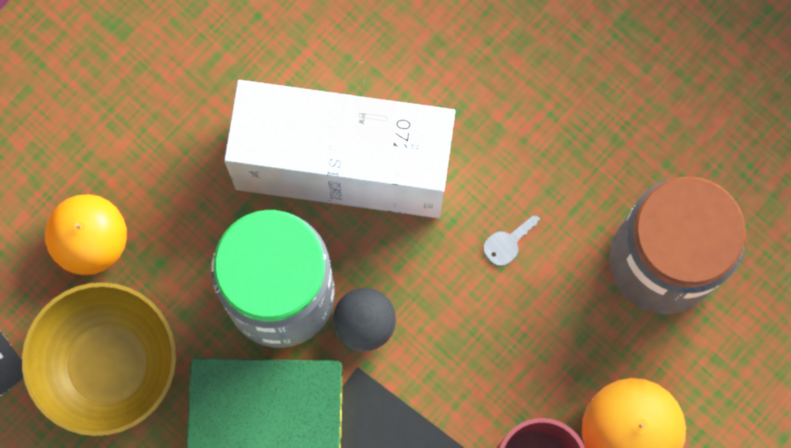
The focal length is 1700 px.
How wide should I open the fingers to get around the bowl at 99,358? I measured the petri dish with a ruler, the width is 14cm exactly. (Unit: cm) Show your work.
Depth ≈ 128.1 cm
Opposite edges: (22, 359), (174, 359)
Span in pixels = 174 − 22 = 152 px
True span = depth × span in pixels ÷ focal length = 128.1 × 152 ÷ 1700 = 11.5 cm
